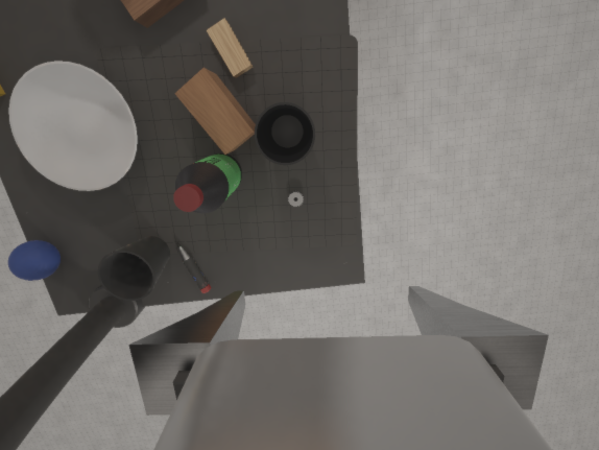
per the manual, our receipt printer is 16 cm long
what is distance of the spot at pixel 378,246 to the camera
126.4 cm
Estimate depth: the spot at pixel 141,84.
46.5 cm
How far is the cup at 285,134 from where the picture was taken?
48.6 cm
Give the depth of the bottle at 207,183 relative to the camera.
37.3 cm
